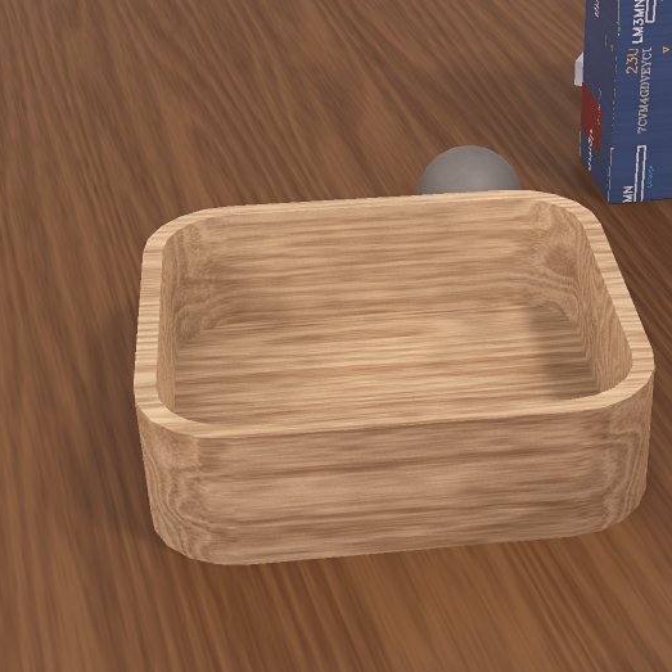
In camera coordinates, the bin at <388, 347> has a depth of 70.7 cm.
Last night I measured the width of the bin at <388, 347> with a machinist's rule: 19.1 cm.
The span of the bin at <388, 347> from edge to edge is 19.1 cm.
